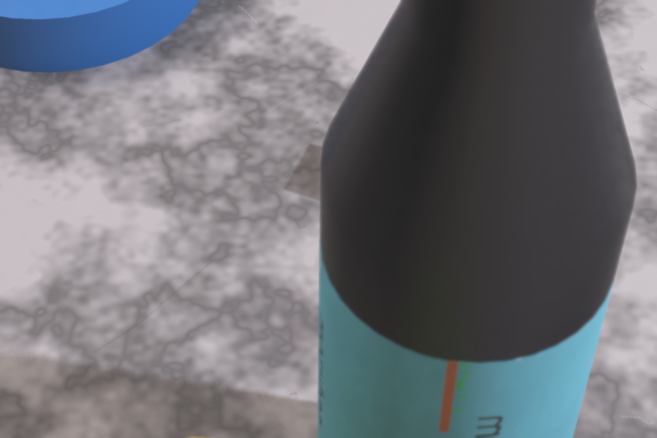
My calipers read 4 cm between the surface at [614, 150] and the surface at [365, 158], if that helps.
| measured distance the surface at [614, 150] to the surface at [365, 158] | 4 cm |
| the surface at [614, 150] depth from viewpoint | 23 cm |
